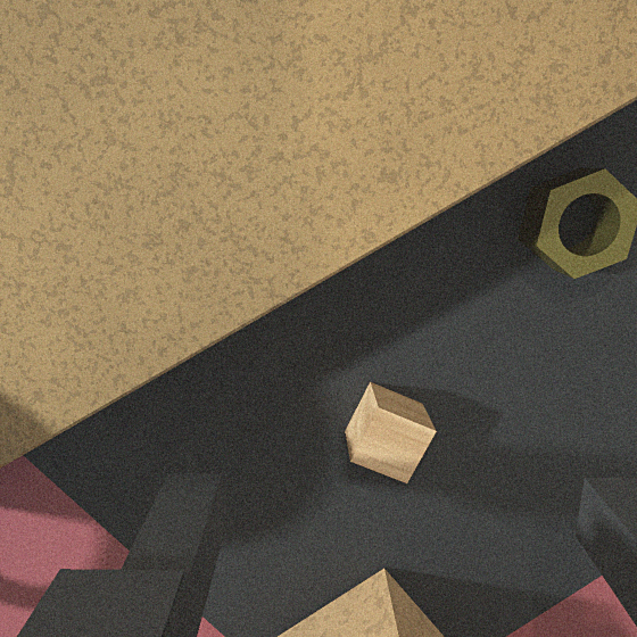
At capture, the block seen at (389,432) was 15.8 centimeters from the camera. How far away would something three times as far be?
47.4 centimeters
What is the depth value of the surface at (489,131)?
10.9 centimeters
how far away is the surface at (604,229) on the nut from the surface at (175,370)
13.2 centimeters
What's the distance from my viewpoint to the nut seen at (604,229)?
15.6 centimeters
